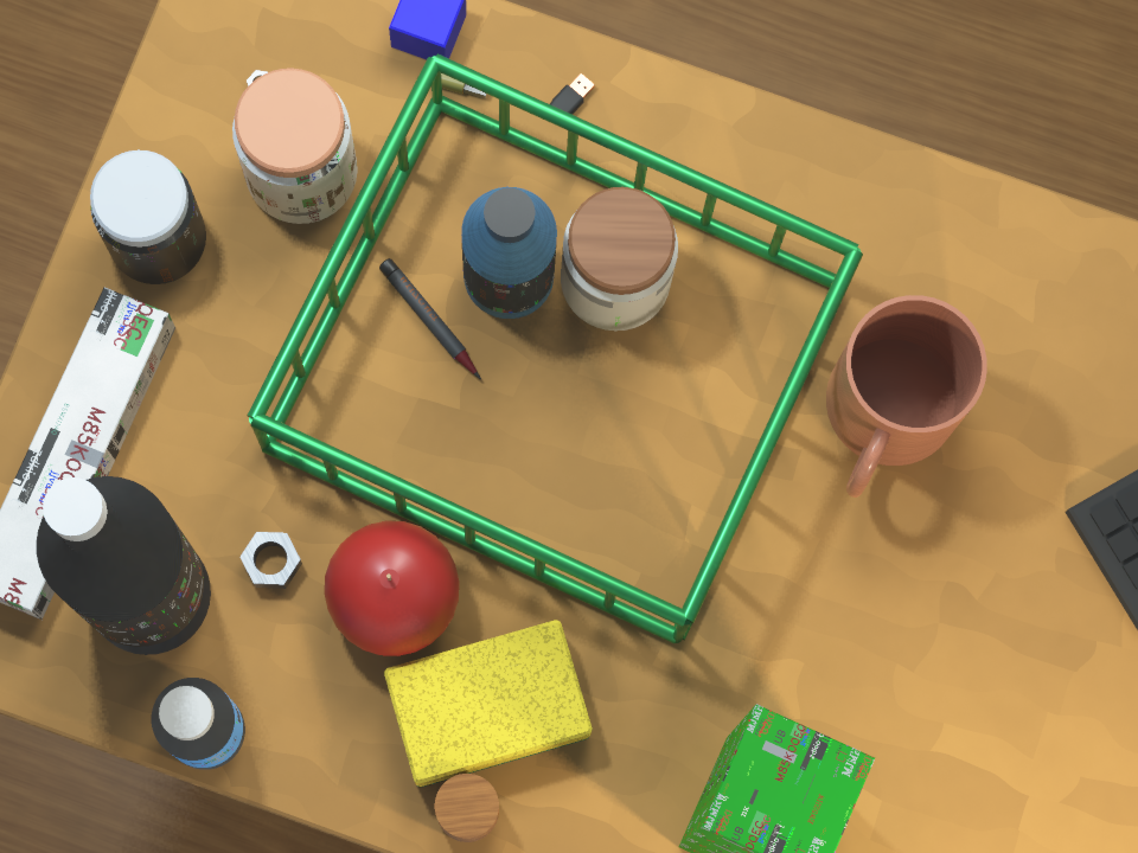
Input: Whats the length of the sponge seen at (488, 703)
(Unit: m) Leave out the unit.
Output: 0.11
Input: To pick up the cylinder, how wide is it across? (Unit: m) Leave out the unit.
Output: 0.04
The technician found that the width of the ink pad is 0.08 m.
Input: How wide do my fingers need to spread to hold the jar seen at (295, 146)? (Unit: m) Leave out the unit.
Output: 0.07
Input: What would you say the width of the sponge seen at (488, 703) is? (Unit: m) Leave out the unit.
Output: 0.07
